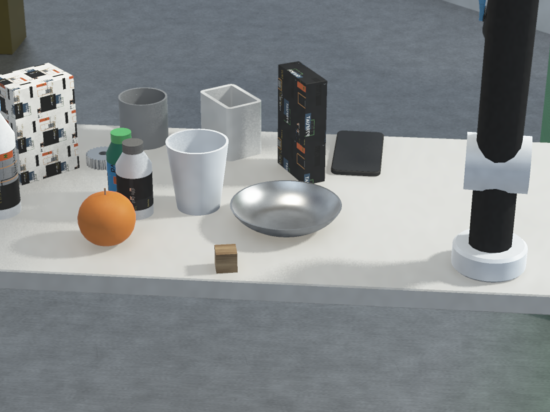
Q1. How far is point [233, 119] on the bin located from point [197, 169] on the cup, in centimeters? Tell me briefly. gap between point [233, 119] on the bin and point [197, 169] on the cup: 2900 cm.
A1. I think there's been a mix-up: it looks like 21 cm, not 2900 cm.

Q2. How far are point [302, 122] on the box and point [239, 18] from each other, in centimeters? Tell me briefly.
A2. Around 303 cm.

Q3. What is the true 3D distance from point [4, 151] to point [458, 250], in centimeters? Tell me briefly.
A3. Straight line: 65 cm.

